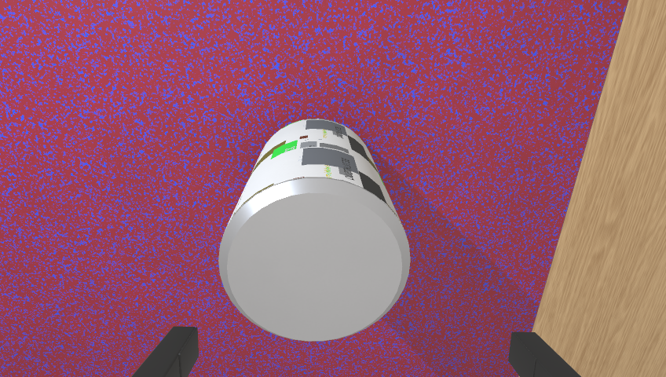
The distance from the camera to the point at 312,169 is 14 centimetres.
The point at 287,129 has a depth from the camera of 22 centimetres.
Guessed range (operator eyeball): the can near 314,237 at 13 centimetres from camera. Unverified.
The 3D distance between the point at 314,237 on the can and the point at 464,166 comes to 15 centimetres.
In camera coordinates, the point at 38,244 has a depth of 26 centimetres.
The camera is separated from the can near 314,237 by 14 centimetres.
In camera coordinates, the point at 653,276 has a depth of 145 centimetres.
